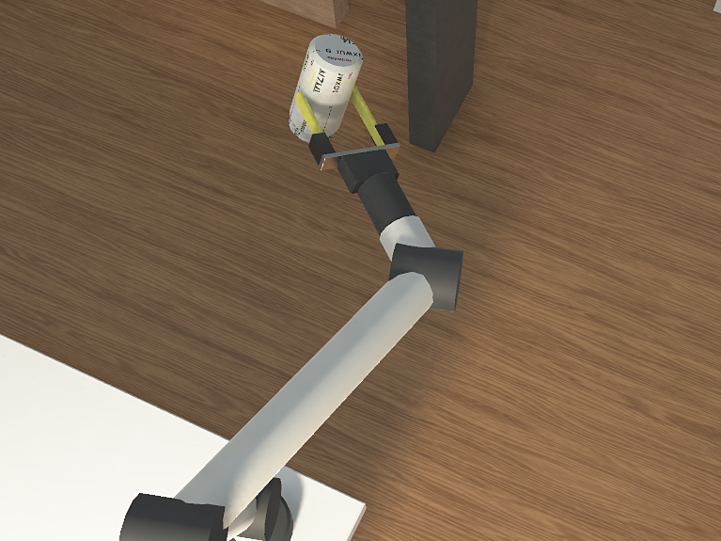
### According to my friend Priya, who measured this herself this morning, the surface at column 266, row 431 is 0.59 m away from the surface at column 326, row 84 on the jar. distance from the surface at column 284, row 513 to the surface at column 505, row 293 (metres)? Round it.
1.23 m

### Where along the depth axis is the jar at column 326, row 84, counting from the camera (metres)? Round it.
Depth: 1.54 m.

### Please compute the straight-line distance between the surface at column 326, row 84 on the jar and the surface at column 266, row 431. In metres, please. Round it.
I get 0.59 m.

